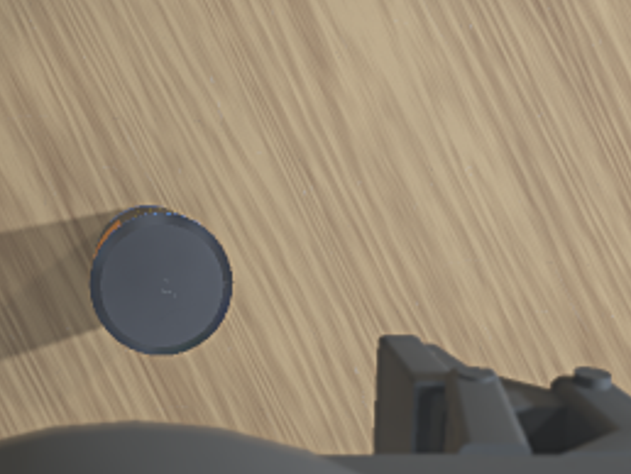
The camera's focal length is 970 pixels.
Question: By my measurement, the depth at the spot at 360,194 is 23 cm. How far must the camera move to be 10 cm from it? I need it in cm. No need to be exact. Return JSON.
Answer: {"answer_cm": 13}

